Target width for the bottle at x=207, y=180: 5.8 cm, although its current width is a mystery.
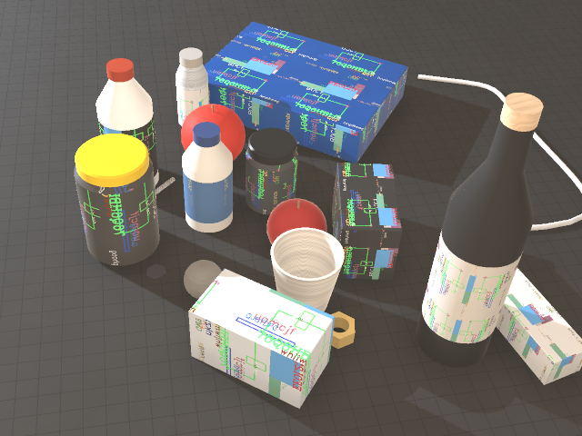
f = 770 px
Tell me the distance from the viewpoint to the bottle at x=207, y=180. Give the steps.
Physical span ~ 5.5 cm
Opposite edges: (183, 177), (232, 177)
Span in the image = 232 - 183 = 49 px
Depth = focal length * physical span / span in the image = 770 * 5.5 / 49 = 86.4 cm
